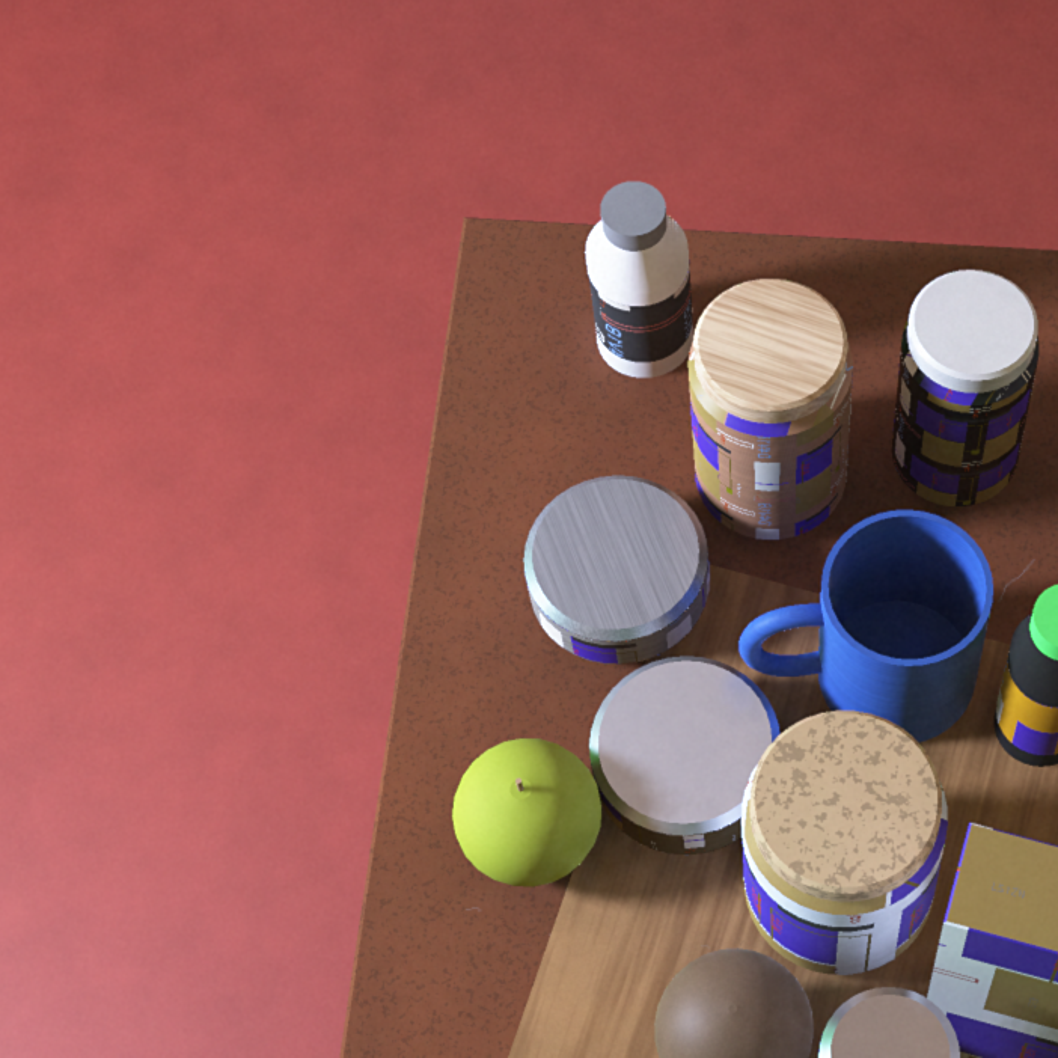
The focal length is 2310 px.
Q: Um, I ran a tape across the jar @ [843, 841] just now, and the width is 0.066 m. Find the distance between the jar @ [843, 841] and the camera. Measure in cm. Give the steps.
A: Actual size = 6.6 cm, as given
Edges: (743, 843), (944, 843)
Size in the image = 944 - 743 = 201 px
Distance = focal length * actual size / size in the image = 2310 * 6.6 / 201 = 75.9 cm
